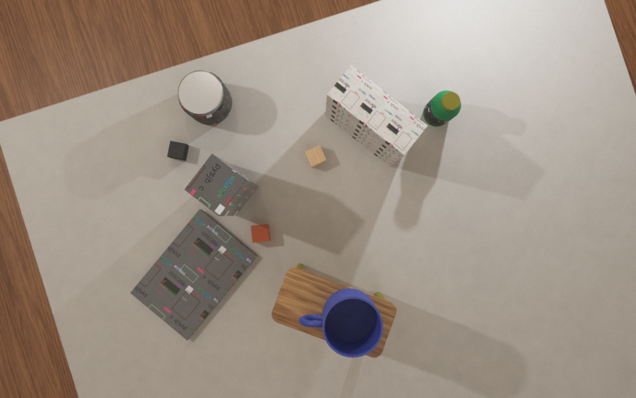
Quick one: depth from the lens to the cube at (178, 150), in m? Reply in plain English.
Roughly 1.231 meters from the viewpoint.

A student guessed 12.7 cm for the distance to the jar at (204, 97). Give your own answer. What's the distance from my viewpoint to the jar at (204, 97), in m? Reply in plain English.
Approximately 1.153 meters.

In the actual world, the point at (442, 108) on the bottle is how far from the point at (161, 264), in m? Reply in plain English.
My estimate is 0.585 meters.

